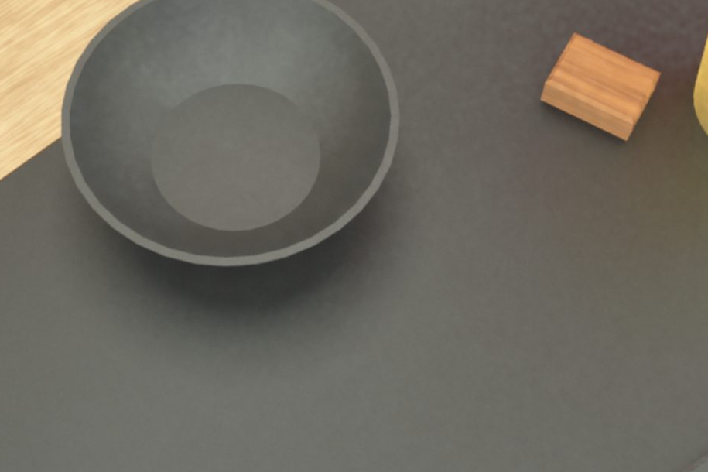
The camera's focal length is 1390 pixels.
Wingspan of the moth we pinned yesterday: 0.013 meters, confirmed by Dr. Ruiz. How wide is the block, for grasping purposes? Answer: 0.037 meters
